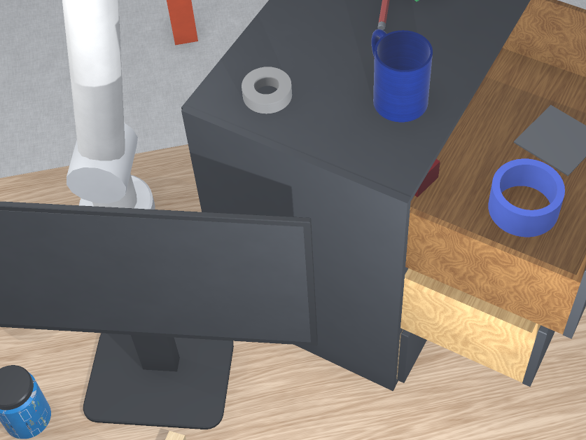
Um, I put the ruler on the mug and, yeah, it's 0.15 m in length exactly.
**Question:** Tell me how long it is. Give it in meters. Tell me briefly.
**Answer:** You said it's 0.15 m.

